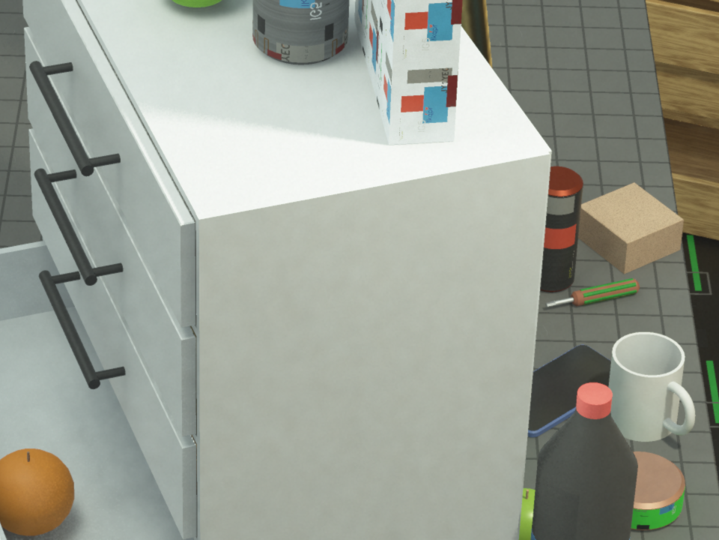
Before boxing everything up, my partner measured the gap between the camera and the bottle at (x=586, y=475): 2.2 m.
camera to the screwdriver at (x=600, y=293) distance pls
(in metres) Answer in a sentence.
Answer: The depth is 2.72 m.
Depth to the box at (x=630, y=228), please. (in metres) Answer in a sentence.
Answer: It's 2.77 m away.
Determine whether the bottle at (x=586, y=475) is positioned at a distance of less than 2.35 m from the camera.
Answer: Yep.
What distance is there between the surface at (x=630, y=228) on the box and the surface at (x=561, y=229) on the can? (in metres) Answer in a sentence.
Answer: It comes to 0.1 m.
